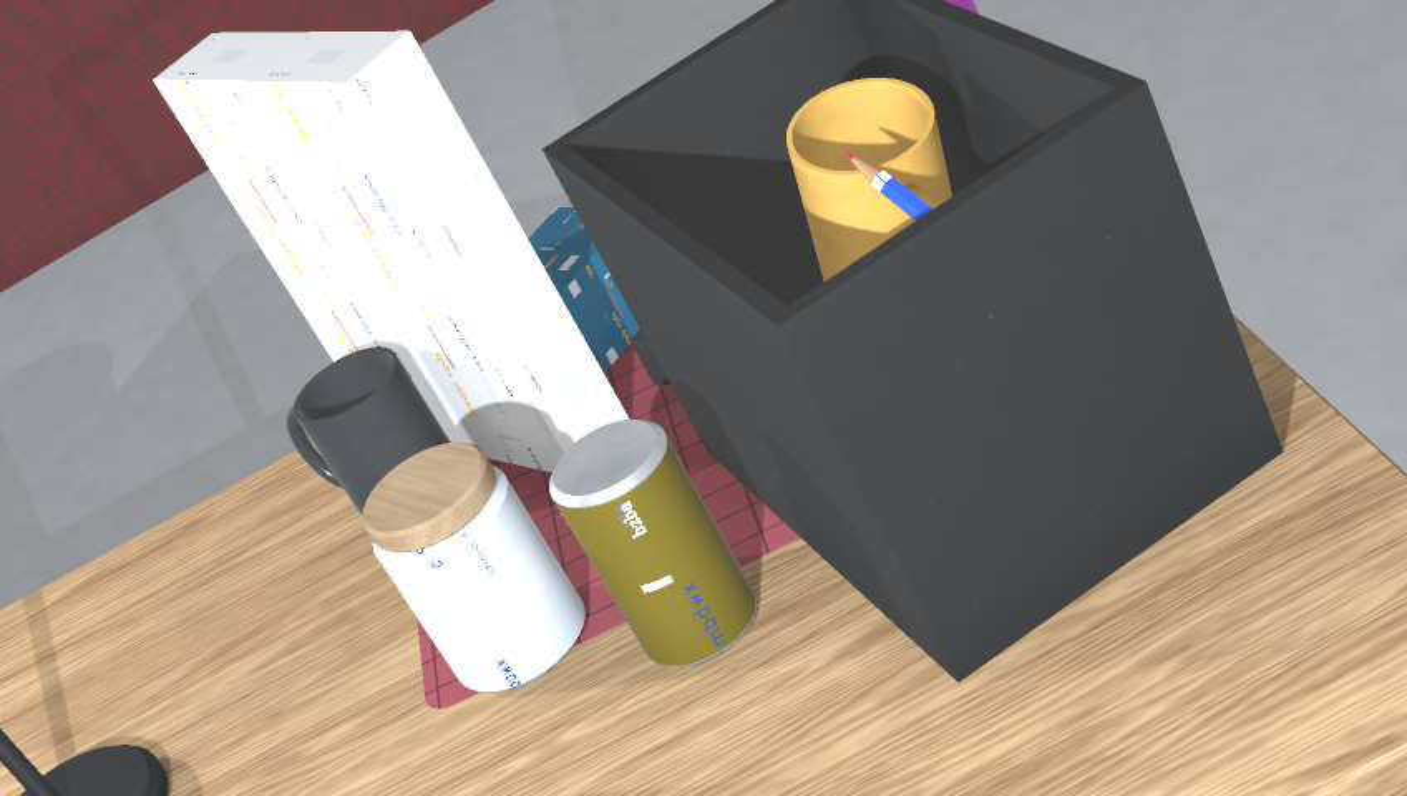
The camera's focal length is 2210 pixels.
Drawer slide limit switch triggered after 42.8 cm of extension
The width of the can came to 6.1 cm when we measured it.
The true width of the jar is 7.4 cm.
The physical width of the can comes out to 6.1 cm.
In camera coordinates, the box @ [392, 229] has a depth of 121.7 cm.
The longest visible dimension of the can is 12.7 cm.
